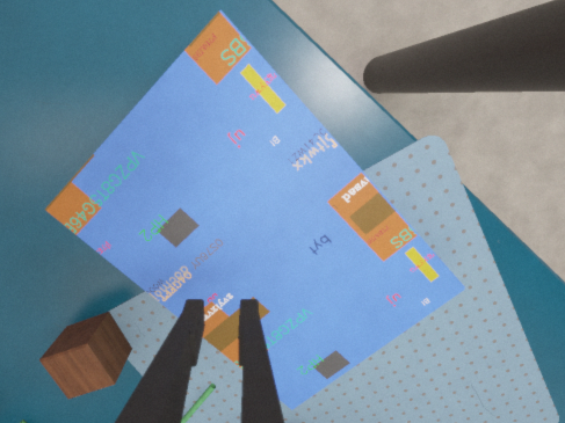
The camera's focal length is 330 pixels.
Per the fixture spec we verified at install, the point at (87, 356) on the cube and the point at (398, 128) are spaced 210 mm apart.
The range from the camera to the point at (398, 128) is 181 mm.
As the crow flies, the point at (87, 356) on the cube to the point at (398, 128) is 210 mm.
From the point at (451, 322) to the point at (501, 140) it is 824 mm.
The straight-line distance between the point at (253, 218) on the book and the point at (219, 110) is 54 mm.
